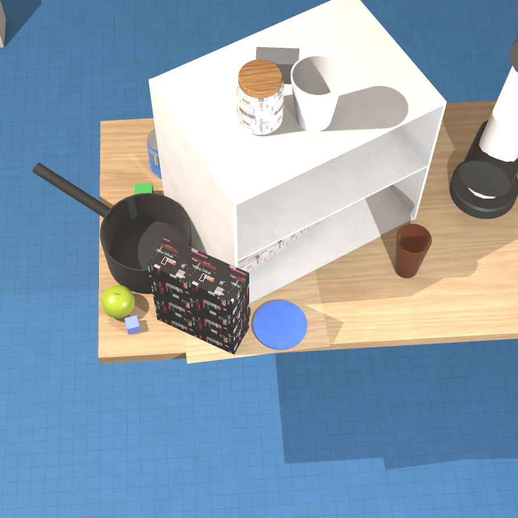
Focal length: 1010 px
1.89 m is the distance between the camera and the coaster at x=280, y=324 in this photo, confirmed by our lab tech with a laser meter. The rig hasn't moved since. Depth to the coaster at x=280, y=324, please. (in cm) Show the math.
Distance = 189.0 cm (given)
So the depth is 189.0 cm.
